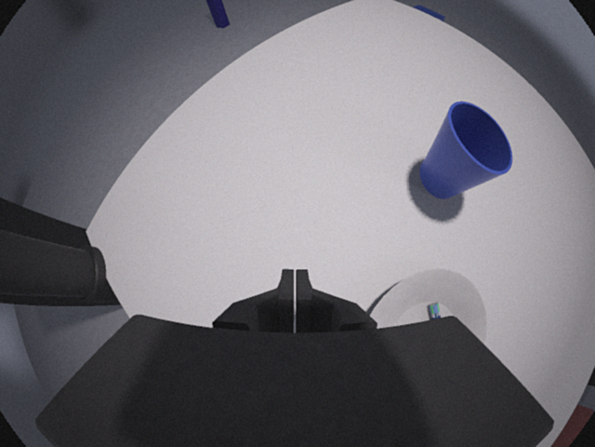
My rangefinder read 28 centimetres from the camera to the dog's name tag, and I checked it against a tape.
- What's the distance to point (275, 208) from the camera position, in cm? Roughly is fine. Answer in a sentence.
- The camera is separated from point (275, 208) by 23 centimetres.
